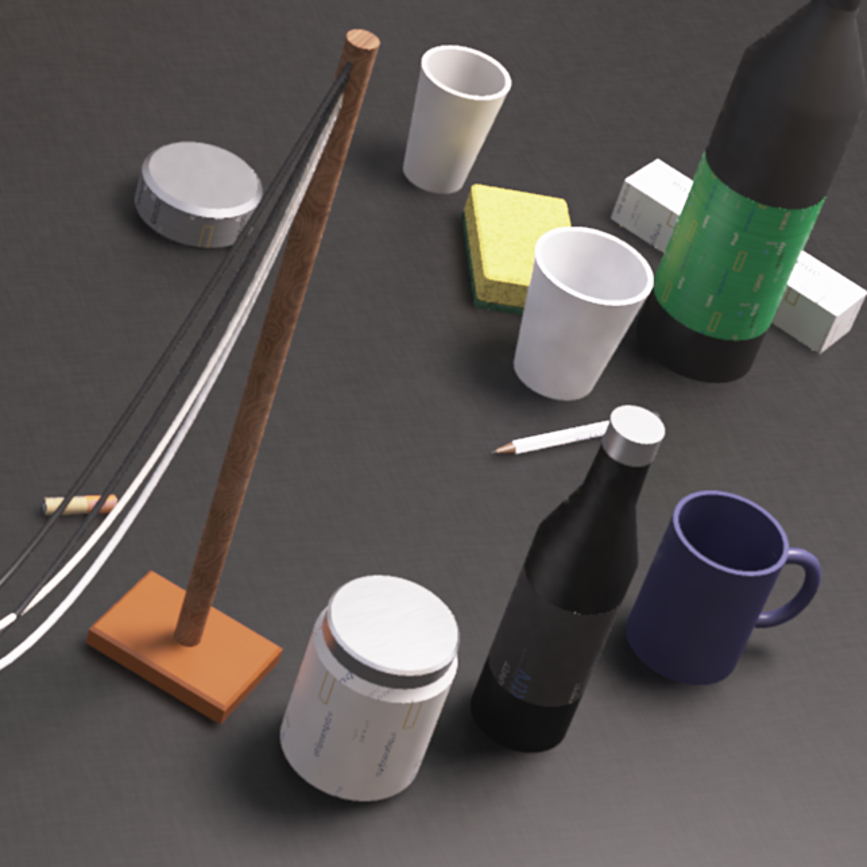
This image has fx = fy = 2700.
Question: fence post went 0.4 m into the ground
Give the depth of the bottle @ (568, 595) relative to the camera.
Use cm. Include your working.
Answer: Physical size ≈ 5.8 cm
Edge pixels: (526, 559), (623, 597)
Size in the image = √((623 - 526)² + (597 - 559)²) = 104 px
Distance from the camera = focal length · physical size / size in the image = 2700 · 5.8 / 104 = 150.6 cm
